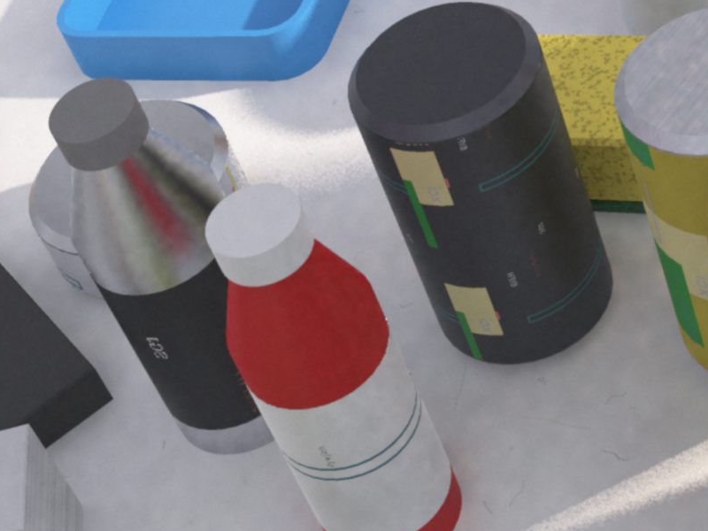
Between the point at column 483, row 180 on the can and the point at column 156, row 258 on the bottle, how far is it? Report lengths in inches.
Measured point to point, the point at column 156, row 258 on the bottle and the point at column 483, row 180 on the can are 4 in apart.
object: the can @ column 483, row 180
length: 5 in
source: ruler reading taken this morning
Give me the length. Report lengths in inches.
The overall length of the can @ column 483, row 180 works out to 5 in.
